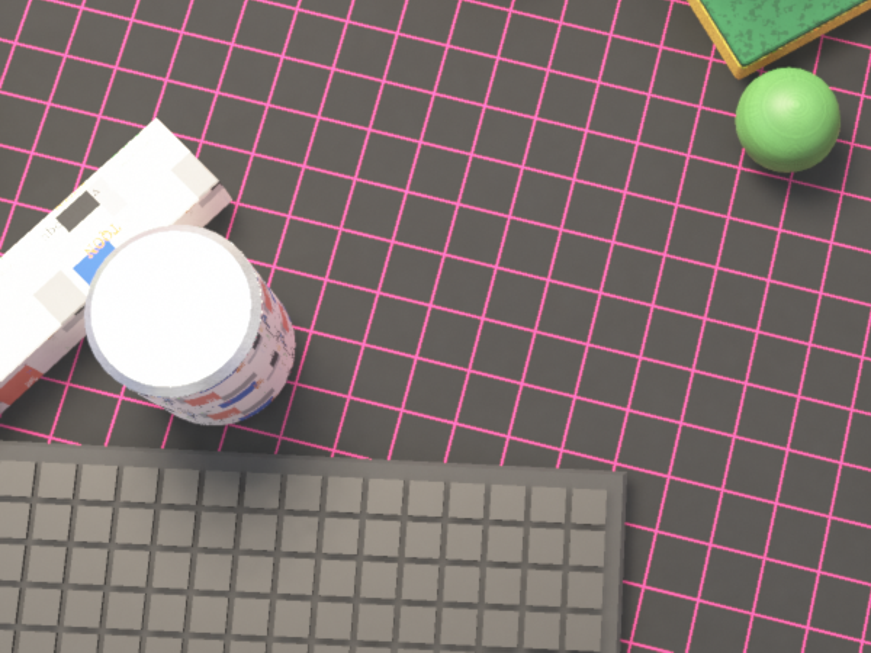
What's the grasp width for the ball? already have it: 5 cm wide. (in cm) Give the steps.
Physical size = 5.0 cm (from the question)
There's nothing to calculate: the width is 5.0 cm.
